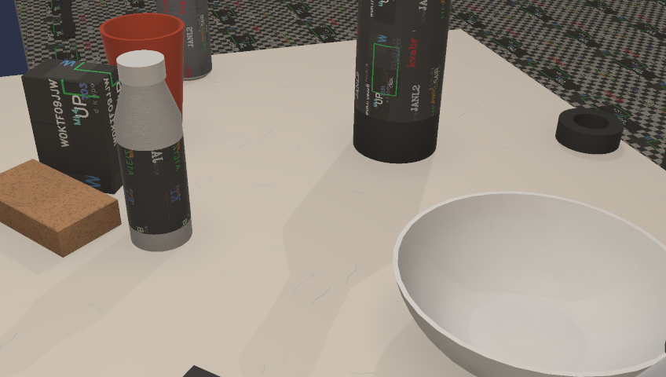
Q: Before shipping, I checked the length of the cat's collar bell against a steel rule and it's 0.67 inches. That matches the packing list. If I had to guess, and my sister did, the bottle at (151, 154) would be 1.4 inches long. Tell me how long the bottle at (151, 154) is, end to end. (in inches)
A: 5.6 inches
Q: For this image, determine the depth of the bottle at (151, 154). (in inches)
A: 19.3 inches
